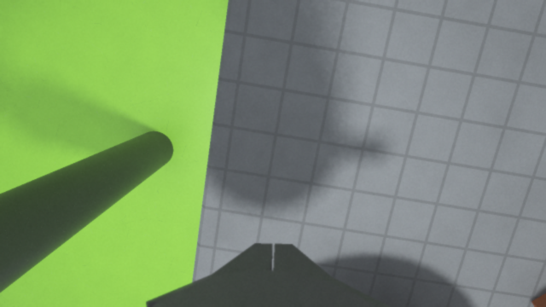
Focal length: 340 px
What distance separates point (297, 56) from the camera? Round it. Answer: approximately 15 centimetres
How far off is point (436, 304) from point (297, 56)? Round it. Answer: approximately 14 centimetres
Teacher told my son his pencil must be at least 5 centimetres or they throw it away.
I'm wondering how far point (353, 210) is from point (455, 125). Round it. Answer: approximately 6 centimetres
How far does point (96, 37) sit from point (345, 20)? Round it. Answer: approximately 80 centimetres
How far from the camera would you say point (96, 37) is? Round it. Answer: approximately 78 centimetres
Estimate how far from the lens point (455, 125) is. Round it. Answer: approximately 16 centimetres
